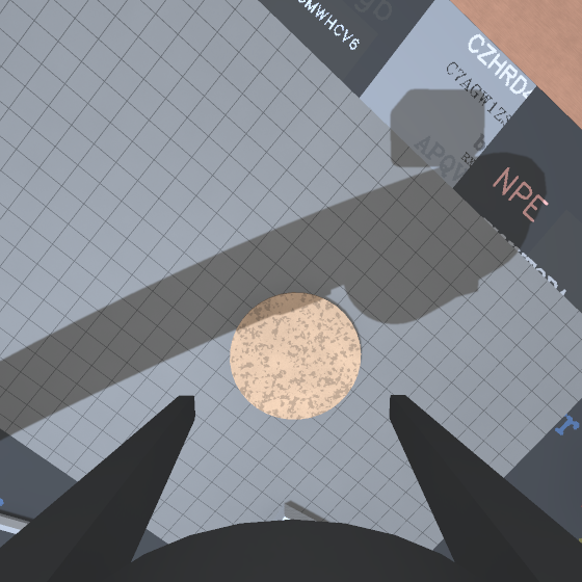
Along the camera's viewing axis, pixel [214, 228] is 8.3 in out.
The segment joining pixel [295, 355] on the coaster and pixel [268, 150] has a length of 5.3 in.
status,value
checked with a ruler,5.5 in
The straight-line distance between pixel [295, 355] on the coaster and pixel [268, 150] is 5.5 in.
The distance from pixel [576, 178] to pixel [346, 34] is 7.2 in.
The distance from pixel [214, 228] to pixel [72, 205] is 3.7 in.
